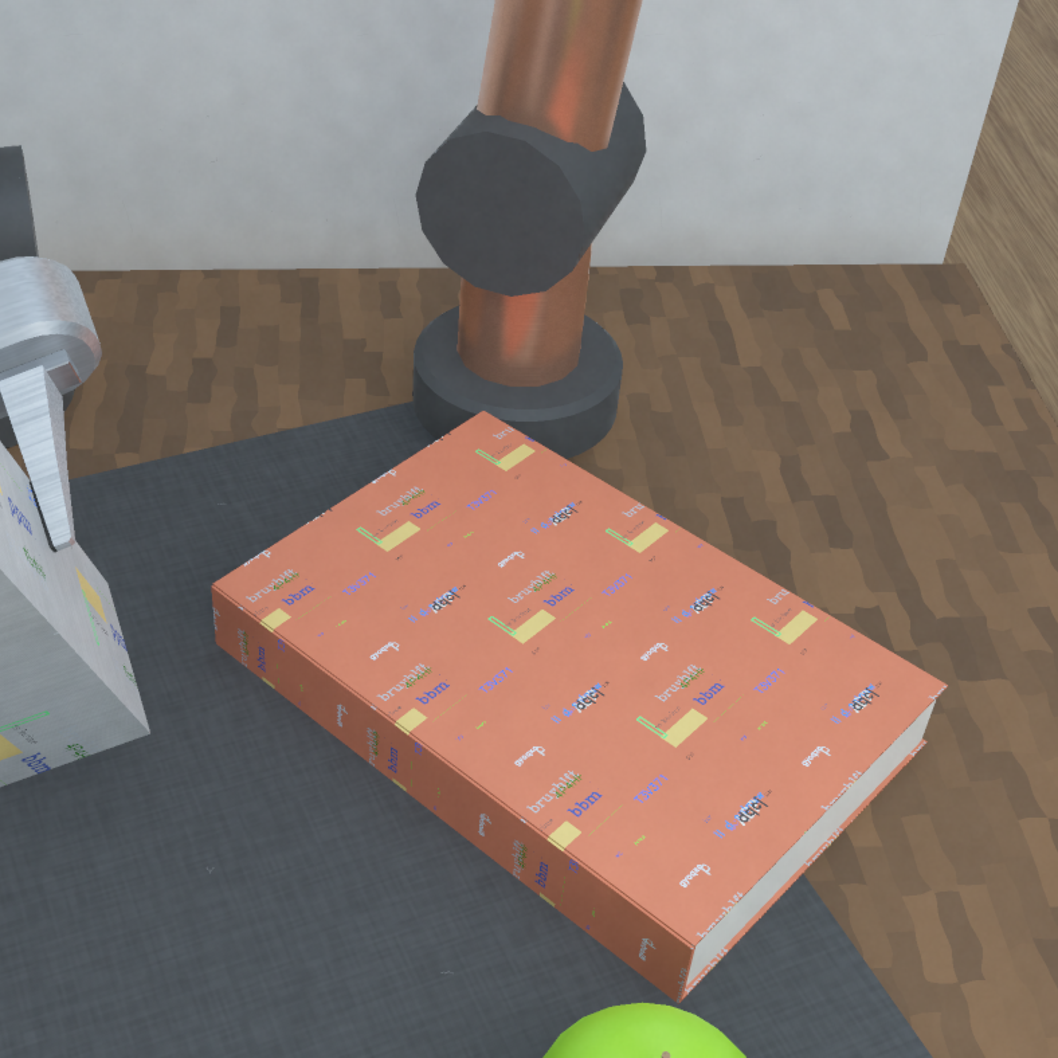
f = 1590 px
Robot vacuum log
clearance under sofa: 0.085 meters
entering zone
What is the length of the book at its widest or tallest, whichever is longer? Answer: 0.248 meters
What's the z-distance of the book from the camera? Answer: 0.622 meters
